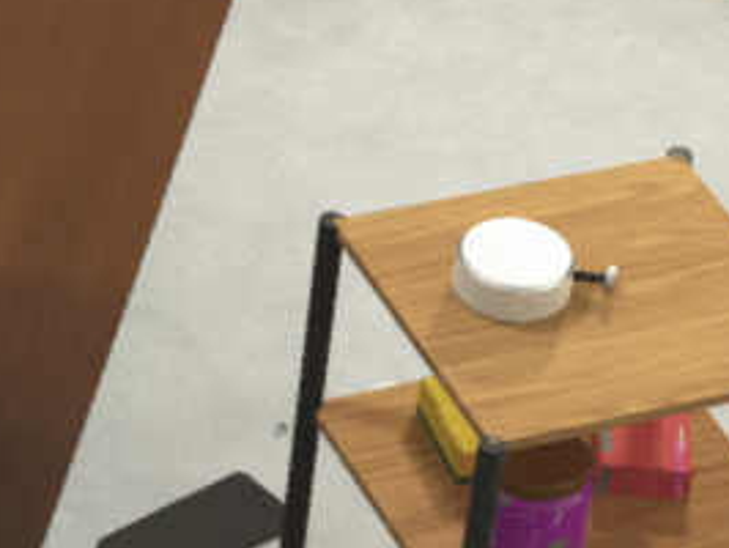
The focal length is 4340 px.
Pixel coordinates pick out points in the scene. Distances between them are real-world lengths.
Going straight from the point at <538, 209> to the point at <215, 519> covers 41 centimetres.
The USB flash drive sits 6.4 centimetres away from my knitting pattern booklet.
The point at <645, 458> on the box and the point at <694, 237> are 17 centimetres apart.
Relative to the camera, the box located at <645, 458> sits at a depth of 321 centimetres.
